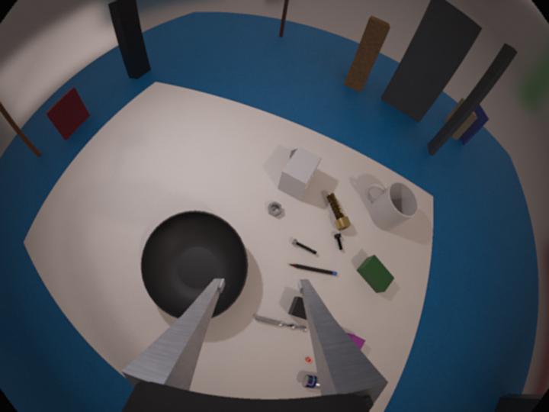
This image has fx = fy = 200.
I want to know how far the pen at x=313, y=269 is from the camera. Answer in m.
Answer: Roughly 0.367 m.
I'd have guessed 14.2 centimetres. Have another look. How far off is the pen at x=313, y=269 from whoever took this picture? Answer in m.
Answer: Roughly 0.367 m.
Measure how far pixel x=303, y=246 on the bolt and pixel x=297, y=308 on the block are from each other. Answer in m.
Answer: Roughly 0.12 m.
